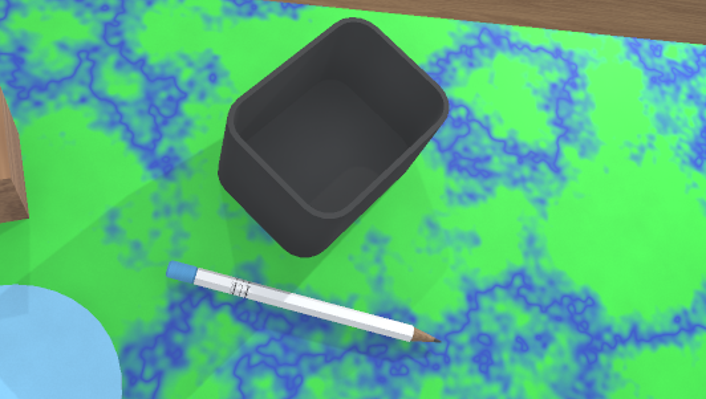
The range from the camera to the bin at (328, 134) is 43 cm.
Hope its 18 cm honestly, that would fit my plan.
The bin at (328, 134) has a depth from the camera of 43 cm.
